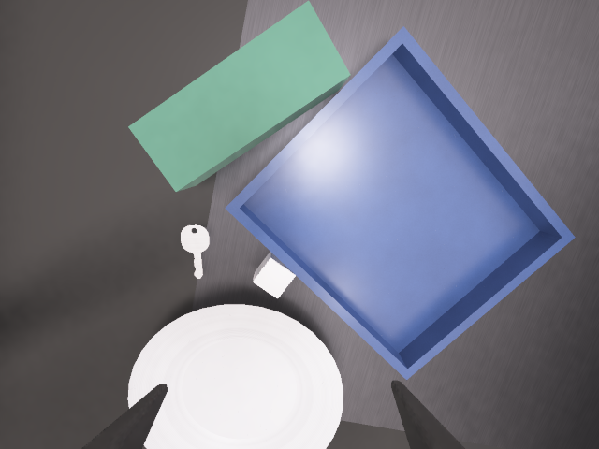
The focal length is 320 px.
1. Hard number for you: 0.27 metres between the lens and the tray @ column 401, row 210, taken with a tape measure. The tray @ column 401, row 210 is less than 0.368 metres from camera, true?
Yes.
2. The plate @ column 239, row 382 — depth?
0.296 metres.
